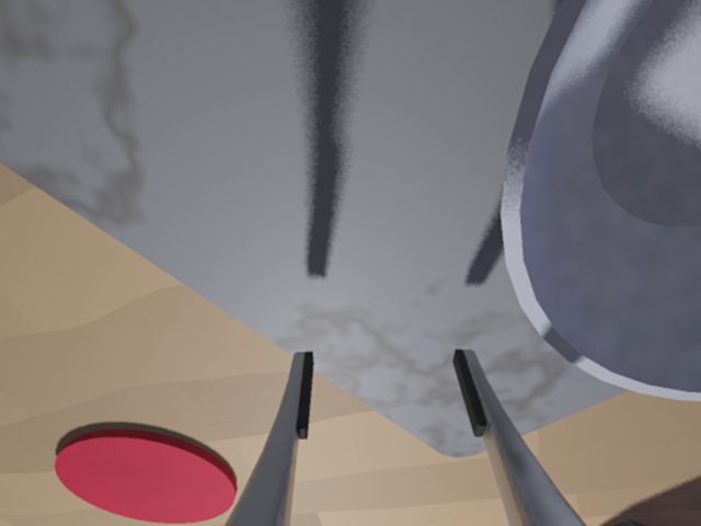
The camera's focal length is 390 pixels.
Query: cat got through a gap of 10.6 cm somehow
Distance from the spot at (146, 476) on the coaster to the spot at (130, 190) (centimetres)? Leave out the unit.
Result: 15.1
